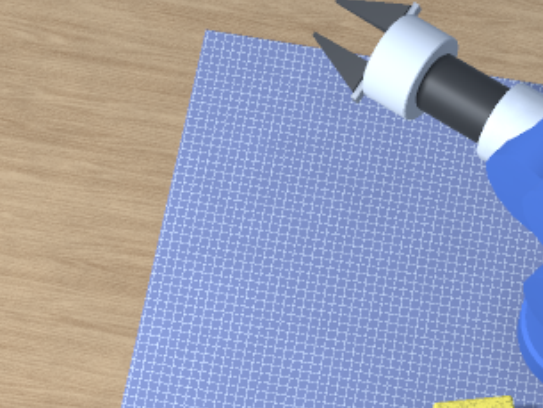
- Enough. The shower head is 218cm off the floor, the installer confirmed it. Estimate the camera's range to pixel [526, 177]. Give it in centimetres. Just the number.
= 200
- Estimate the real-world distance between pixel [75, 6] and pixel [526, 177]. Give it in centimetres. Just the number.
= 130
